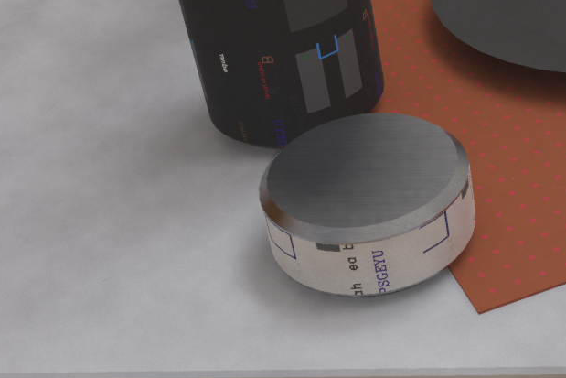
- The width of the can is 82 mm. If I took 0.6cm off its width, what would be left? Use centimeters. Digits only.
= 7.6
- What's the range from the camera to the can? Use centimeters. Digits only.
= 50.4
